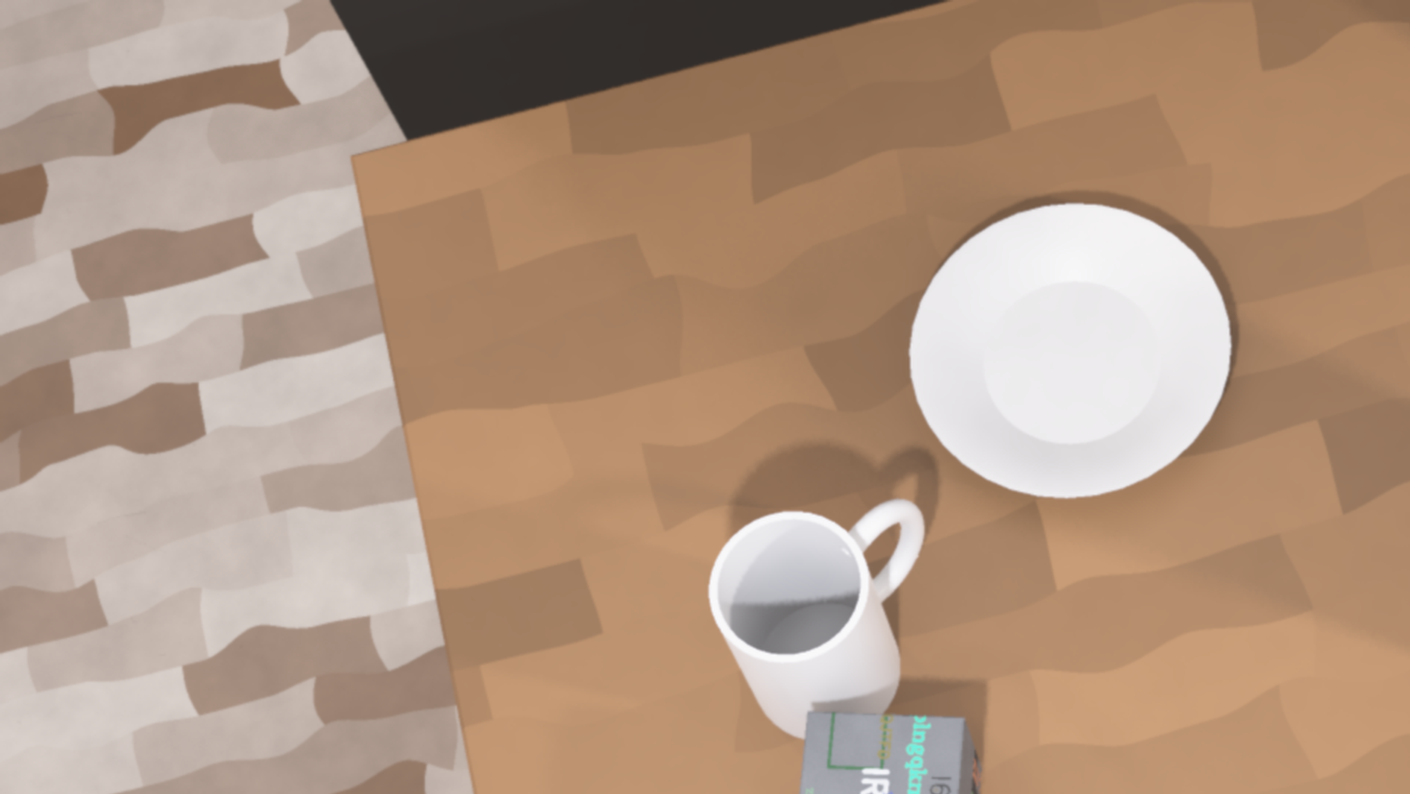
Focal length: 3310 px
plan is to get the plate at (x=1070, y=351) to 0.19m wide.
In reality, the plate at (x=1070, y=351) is 0.14m wide.
